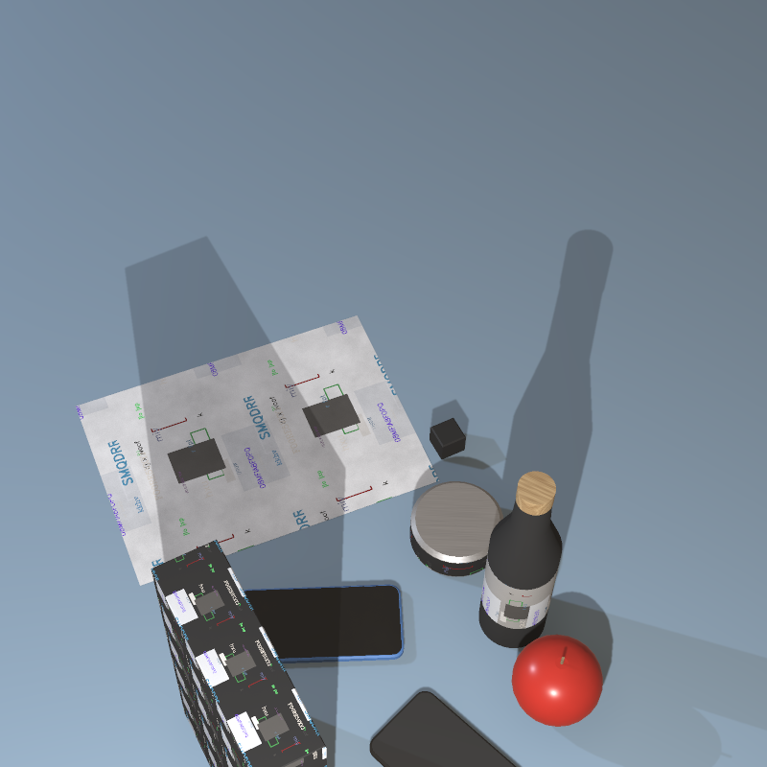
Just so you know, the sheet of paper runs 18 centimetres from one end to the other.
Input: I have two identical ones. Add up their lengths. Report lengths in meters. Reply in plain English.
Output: That would be 0.36 m.
